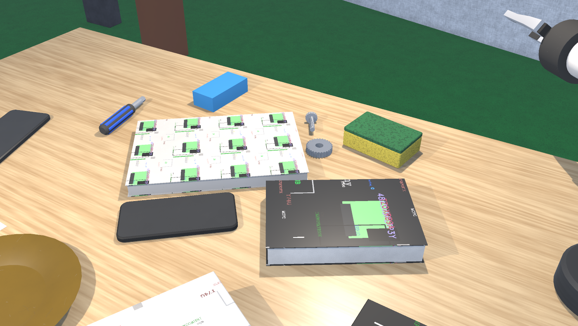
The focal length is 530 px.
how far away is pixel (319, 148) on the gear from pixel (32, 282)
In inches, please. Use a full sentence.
The segment joining pixel (319, 148) on the gear and pixel (32, 282) has a length of 16.2 in.
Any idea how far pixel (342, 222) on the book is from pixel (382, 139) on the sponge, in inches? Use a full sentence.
The 3D distance between pixel (342, 222) on the book and pixel (382, 139) on the sponge comes to 7.4 in.
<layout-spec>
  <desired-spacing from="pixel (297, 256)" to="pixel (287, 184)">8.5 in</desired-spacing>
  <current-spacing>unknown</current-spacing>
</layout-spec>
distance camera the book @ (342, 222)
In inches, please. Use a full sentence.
The depth of the book @ (342, 222) is 24.3 in.
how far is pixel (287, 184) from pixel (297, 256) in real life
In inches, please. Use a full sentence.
The segment joining pixel (297, 256) and pixel (287, 184) has a length of 4.5 in.
